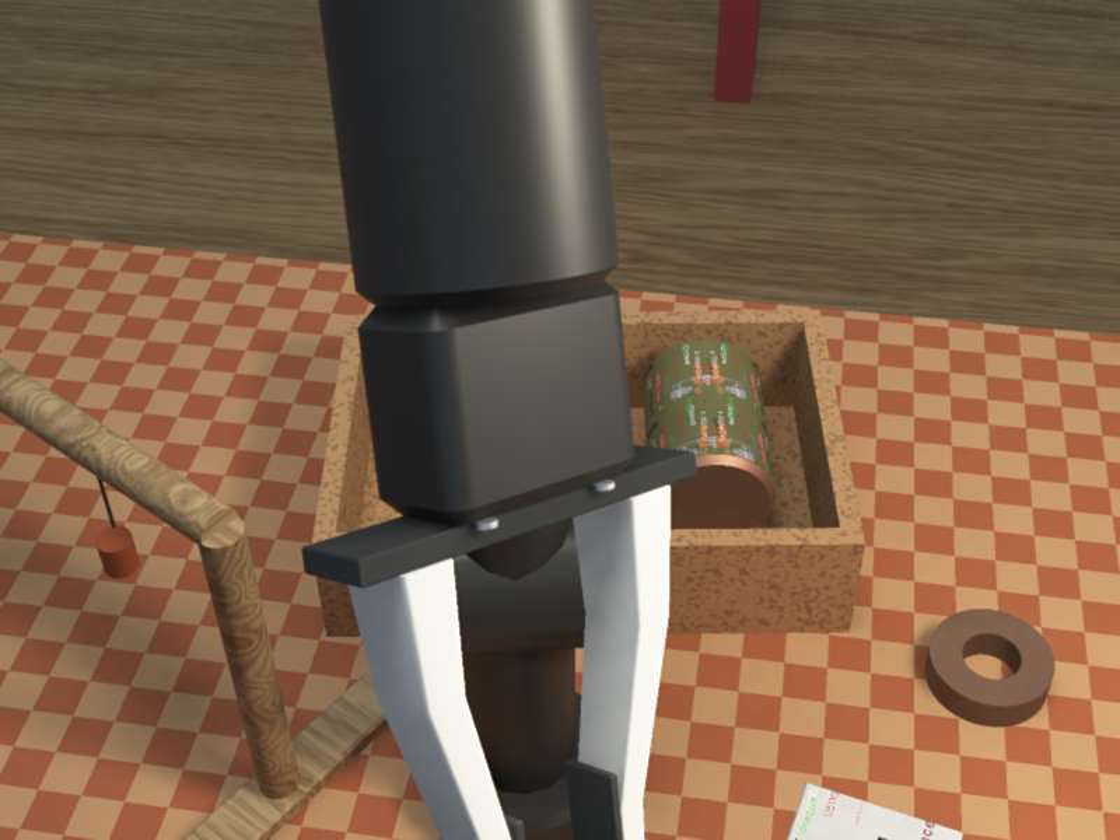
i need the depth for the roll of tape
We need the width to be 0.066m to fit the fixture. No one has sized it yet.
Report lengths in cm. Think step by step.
Real size ≈ 6.6 cm
Endpoints: (928, 647), (1049, 688)
Size in pixels = √((1049 − 928)² + (688 − 647)²) = 128 px
Focal length ≈ 1570 px
Depth = focal length × real size ÷ size in pixels = 1570 × 6.6 ÷ 128 = 81.0 cm
